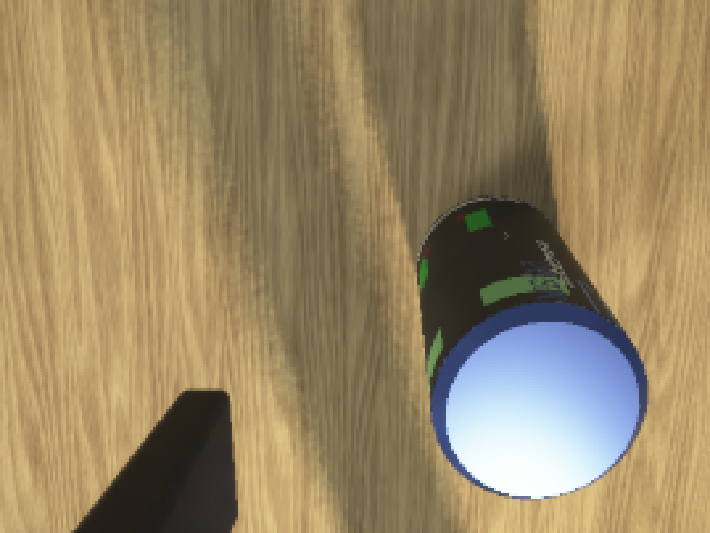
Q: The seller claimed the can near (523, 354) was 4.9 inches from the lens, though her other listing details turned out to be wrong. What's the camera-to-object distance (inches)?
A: Around 8.8 inches.
